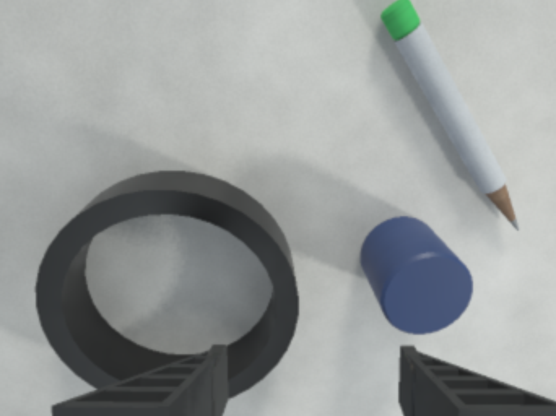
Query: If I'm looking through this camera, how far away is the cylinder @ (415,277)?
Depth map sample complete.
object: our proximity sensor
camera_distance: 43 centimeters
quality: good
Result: 15 centimeters
